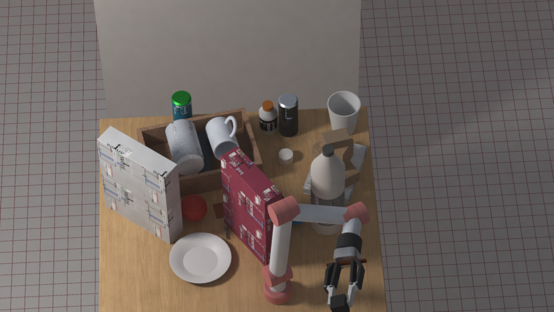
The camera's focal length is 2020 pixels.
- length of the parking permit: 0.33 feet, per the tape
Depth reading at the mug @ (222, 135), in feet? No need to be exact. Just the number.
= 18
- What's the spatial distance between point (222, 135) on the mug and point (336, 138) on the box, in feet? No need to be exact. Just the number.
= 1
